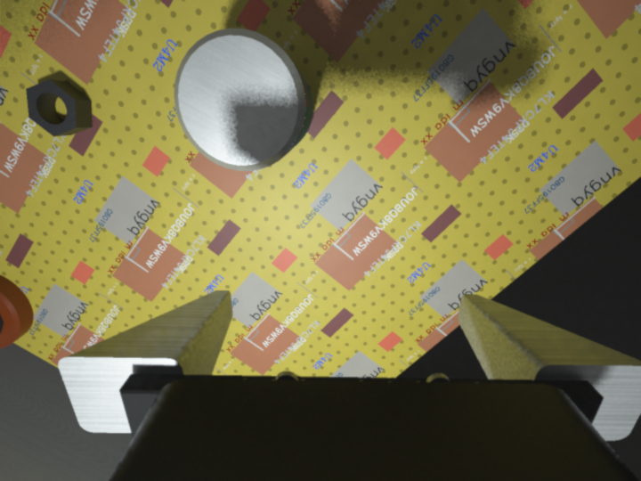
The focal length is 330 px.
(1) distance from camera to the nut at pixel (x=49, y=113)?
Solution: 11 in
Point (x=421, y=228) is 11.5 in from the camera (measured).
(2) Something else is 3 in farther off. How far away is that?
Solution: 14.5 in
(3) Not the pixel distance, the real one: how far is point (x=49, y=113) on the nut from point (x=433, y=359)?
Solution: 25.1 in
